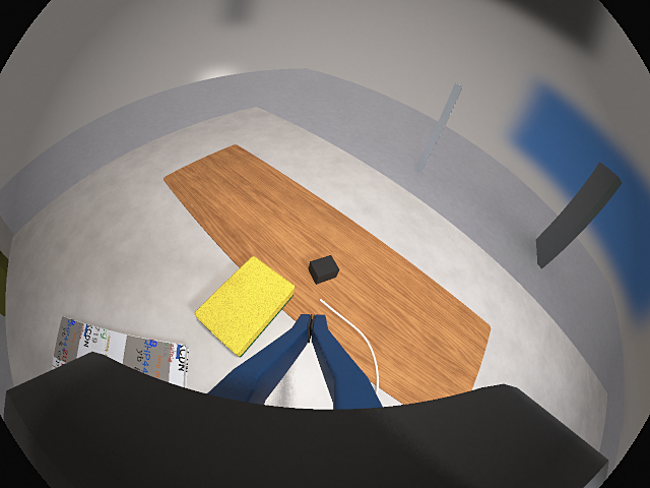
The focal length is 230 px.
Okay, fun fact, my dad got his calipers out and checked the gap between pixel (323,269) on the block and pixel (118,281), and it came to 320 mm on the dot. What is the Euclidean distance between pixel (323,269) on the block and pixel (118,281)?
320 mm
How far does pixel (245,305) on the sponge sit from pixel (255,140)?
approx. 451 mm
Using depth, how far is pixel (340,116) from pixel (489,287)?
approx. 2701 mm
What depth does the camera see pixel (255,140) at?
approx. 531 mm
